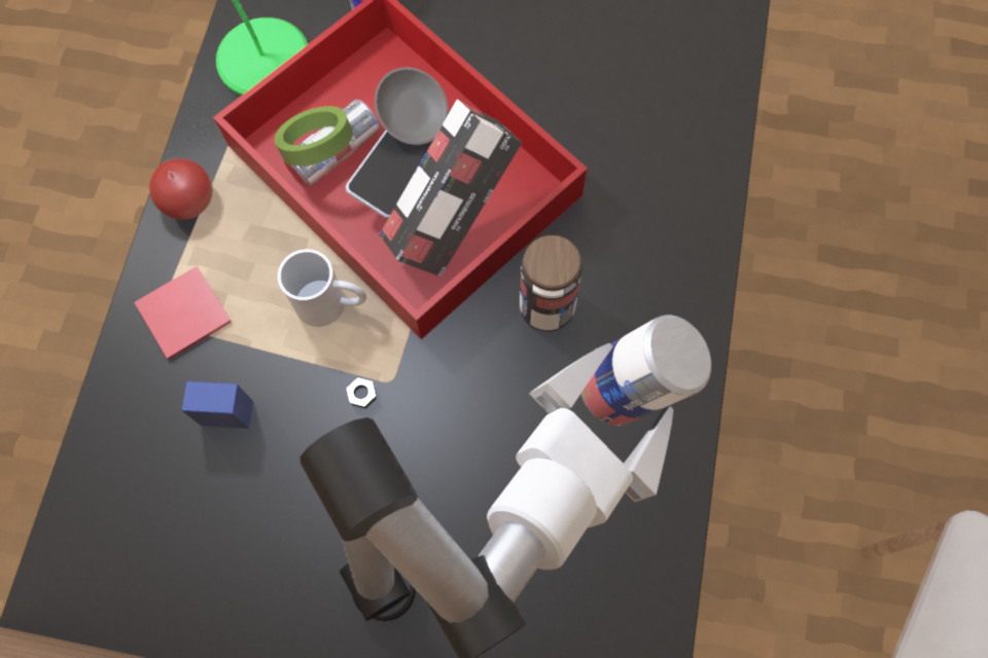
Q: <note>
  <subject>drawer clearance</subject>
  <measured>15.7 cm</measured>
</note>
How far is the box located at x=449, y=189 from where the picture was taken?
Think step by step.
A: Real size: about 20.6 cm
Edges: (407, 263), (491, 117)
Size in the image = sqrt((491 - 407)^2 + (263 - 117)^2) = 168 px
Focal length: about 950 px
Depth = focal length * real size / size in the image = 950 * 20.6 / 168 = 116.5 cm
